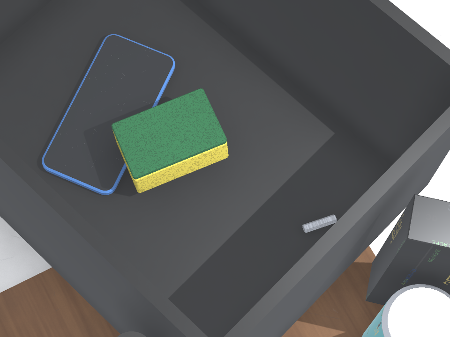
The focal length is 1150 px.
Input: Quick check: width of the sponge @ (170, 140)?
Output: 0.091 m.
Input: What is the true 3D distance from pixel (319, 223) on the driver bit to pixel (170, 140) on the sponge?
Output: 0.156 m.
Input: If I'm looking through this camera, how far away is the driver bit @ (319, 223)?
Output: 1.043 m.
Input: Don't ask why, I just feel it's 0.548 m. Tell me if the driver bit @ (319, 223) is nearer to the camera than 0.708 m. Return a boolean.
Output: False
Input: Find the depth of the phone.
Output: 1.086 m.
